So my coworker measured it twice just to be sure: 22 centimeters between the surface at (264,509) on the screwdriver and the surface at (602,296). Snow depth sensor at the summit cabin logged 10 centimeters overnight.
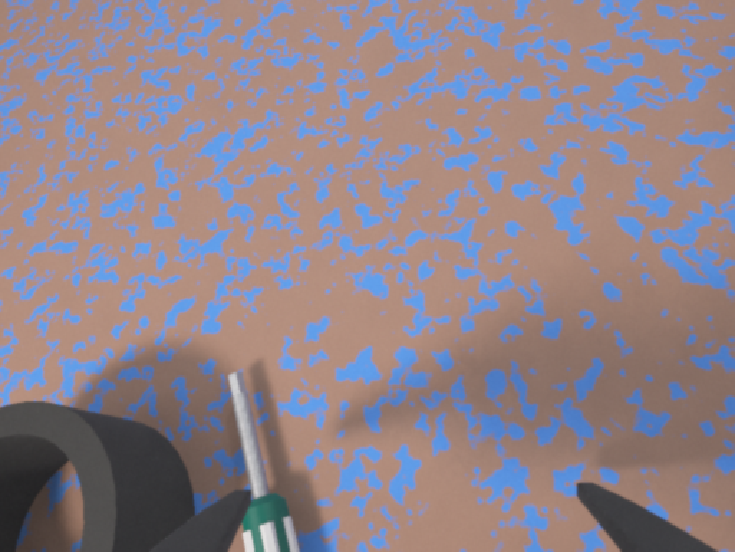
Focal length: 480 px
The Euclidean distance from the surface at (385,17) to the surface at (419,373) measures 31 centimeters.
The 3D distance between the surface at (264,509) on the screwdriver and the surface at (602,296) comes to 22 centimeters.
